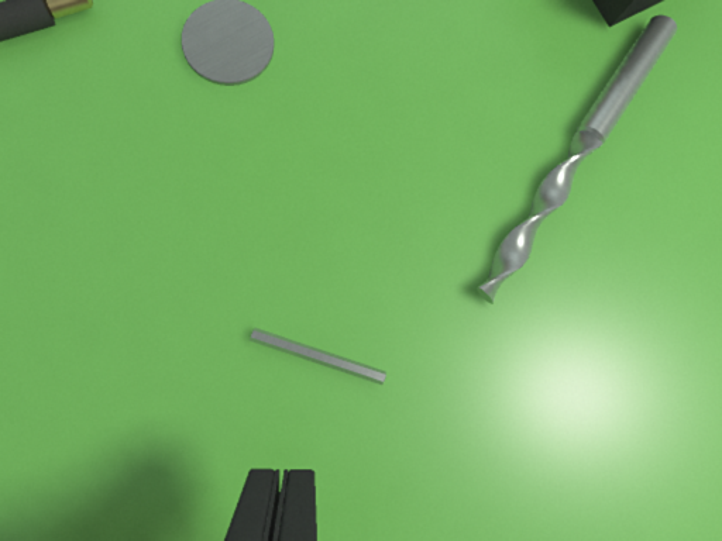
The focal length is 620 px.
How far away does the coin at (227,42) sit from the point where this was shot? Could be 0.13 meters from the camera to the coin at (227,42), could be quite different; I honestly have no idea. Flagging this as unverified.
0.165 meters
